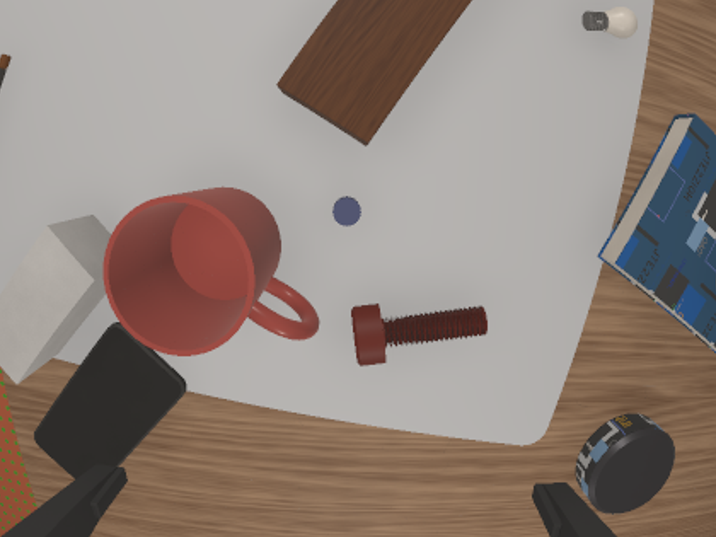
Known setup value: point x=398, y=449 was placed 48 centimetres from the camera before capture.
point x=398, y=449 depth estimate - 48 centimetres.
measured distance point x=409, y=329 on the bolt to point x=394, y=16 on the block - 26 centimetres.
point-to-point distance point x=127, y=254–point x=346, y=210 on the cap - 18 centimetres.
